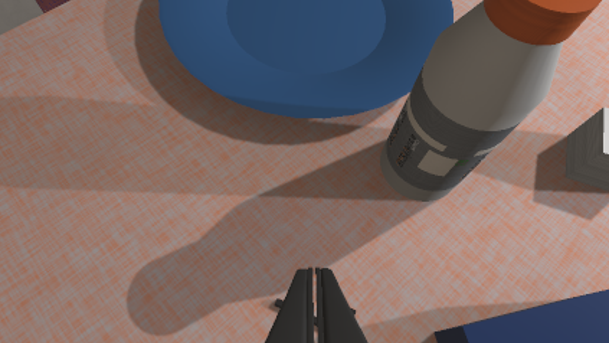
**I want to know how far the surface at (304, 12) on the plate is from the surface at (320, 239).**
around 0.16 m

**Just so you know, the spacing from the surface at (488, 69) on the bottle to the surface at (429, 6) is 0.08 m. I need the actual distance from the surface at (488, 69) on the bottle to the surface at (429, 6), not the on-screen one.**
0.08 m

